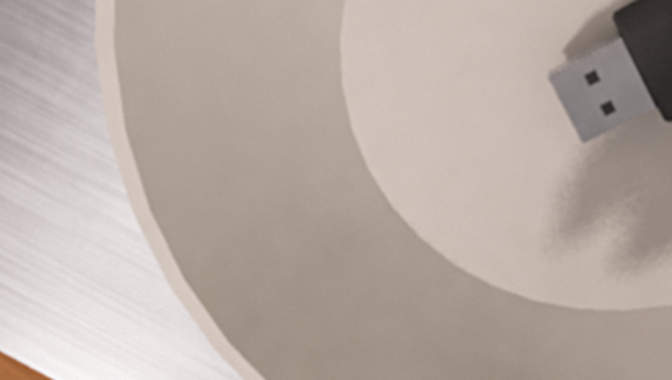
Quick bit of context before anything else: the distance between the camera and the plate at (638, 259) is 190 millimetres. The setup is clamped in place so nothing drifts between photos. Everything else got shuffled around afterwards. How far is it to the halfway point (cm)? 9.5
